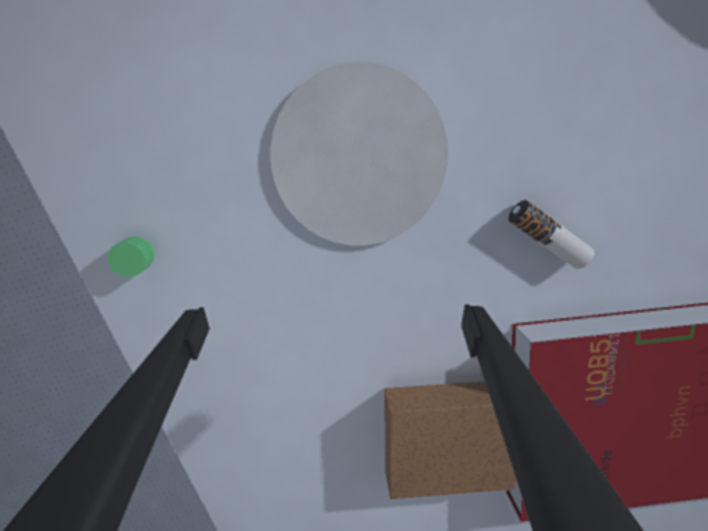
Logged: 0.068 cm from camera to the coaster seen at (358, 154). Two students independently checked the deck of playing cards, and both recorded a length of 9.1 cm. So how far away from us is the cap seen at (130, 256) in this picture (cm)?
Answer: around 21.3 cm
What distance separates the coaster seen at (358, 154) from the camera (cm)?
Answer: It looks closer to 21.4 cm, so I'd double-check that 0.068 cm.
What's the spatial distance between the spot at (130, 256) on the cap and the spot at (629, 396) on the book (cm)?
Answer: around 29 cm
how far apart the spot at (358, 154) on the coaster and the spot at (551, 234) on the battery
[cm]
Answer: around 11 cm
